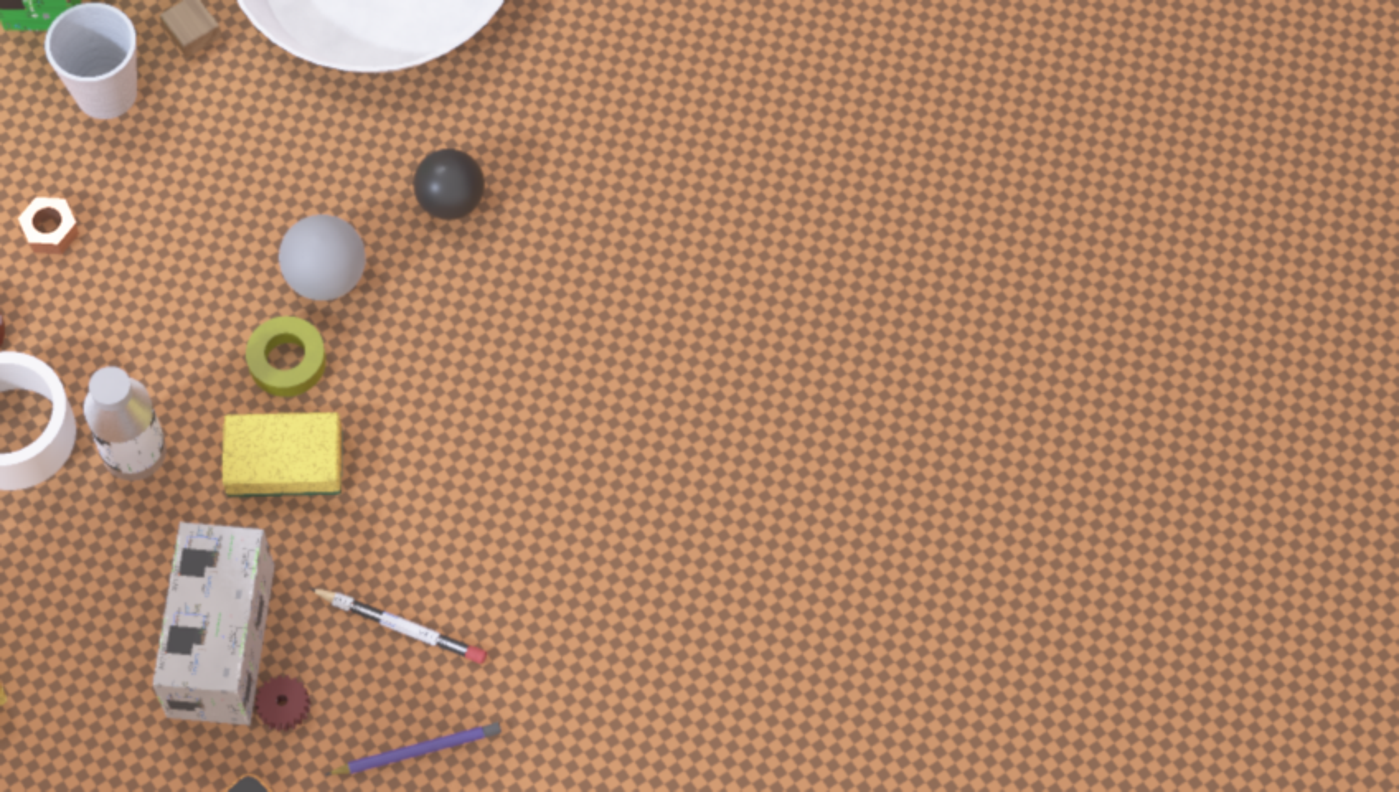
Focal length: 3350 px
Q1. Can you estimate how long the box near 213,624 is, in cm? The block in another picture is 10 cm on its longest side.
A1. 14cm

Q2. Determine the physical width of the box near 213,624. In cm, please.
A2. 8cm

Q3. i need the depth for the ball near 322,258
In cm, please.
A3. 257cm

